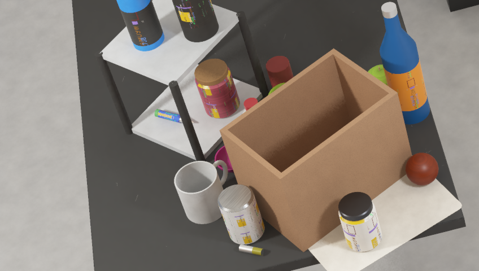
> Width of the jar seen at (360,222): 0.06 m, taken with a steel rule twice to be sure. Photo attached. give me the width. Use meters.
0.06 m.
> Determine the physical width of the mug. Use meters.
0.08 m.
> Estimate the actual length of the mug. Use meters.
0.11 m.
